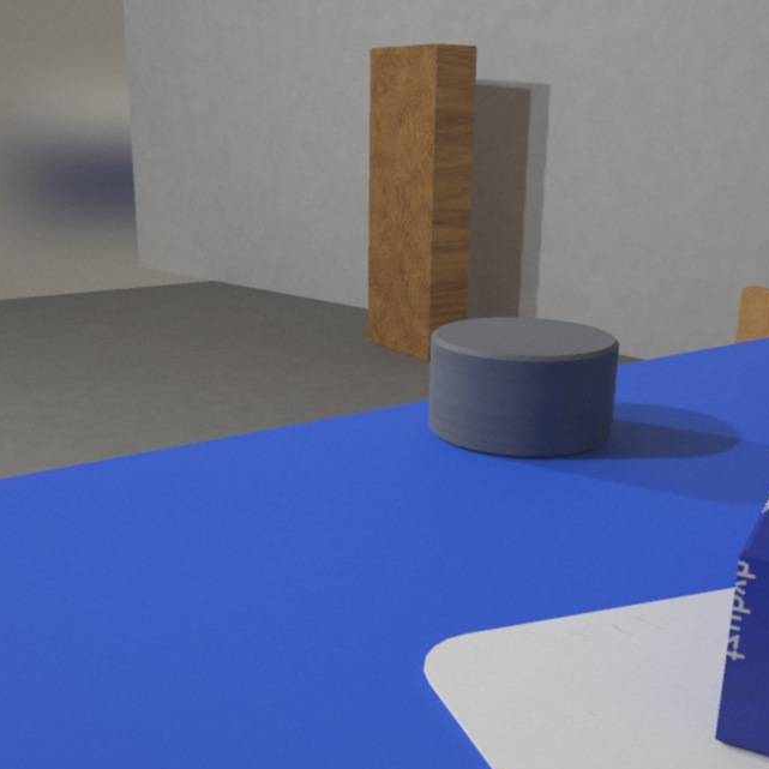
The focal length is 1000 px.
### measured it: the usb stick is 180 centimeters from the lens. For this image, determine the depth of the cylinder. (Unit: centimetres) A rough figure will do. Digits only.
23

